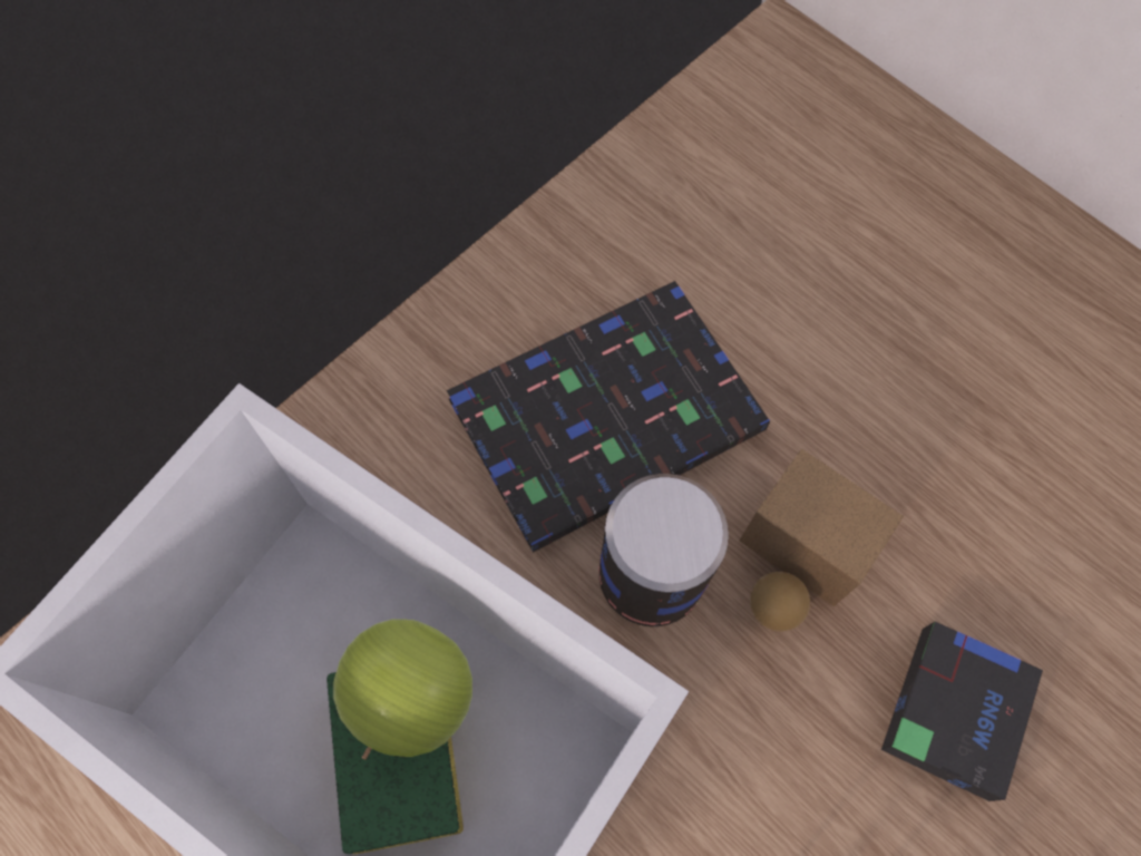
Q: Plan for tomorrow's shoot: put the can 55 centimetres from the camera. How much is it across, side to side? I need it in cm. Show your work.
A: Distance ≈ 60.1 cm
Edges: (606, 523), (713, 576)
Apparent size = √((713 - 606)² + (576 - 523)²) = 119 px
Focal length ≈ 1010 px
Real size = distance · apparent size / focal length = 60.1 · 119 / 1010 = 7.1 cm
